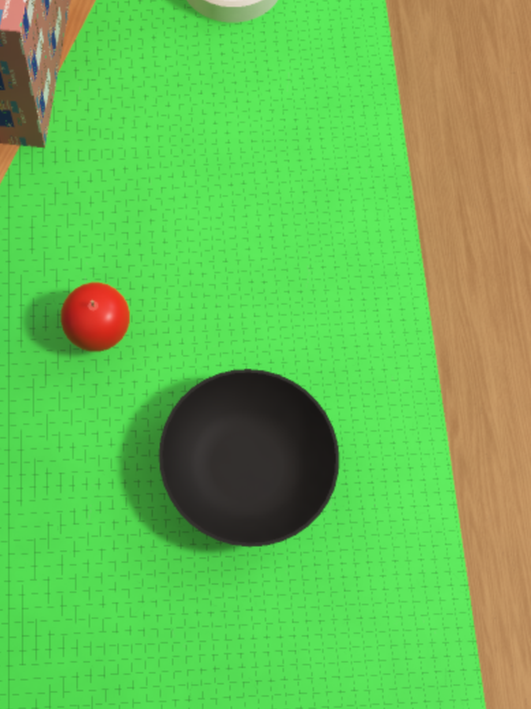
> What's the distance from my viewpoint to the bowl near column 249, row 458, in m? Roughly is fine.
1.11 m
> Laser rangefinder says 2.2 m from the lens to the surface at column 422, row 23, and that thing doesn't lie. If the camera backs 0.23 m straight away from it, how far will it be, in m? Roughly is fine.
2.43 m
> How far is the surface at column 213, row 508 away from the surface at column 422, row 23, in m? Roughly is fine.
1.34 m
